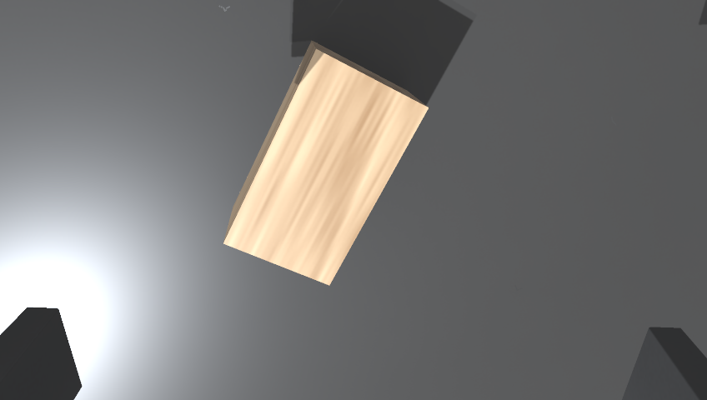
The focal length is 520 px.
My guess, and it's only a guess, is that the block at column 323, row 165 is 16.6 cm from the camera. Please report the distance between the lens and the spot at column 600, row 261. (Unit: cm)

roughly 19.2 cm

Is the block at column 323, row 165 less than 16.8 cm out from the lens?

yes

